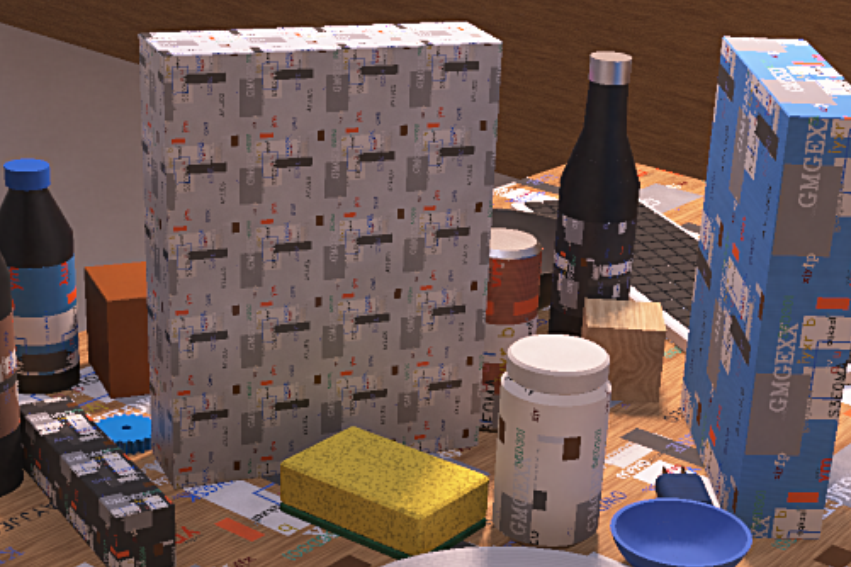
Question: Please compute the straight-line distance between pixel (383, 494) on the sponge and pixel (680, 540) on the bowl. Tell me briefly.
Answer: About 18.6 centimeters.

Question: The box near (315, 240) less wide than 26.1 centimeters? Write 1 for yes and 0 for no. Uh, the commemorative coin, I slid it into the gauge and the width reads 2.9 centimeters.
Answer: 1

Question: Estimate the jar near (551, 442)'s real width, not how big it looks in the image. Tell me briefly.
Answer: Close to 6.5 centimeters.

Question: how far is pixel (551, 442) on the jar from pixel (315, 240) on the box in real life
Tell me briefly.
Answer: They're about 19.6 centimeters apart.

